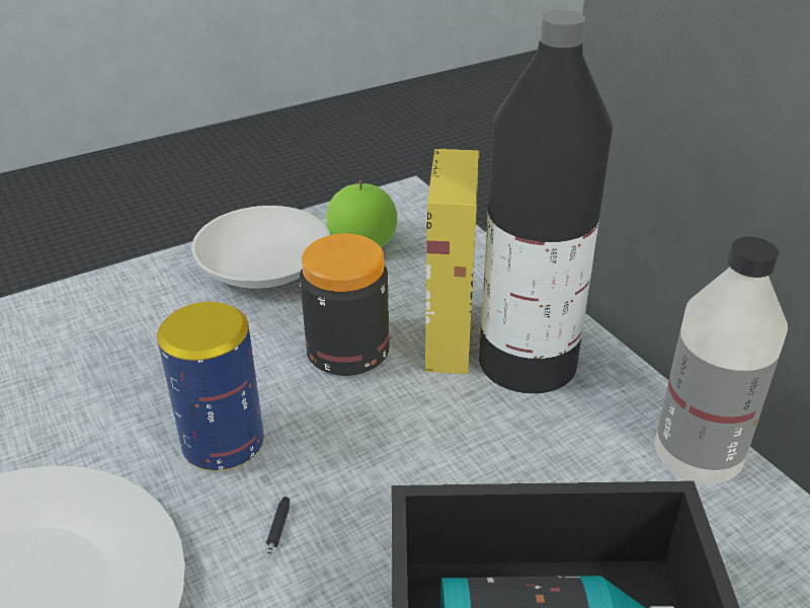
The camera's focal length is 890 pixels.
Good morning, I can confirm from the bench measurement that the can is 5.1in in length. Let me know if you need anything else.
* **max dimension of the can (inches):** 5.1
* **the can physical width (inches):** 2.4
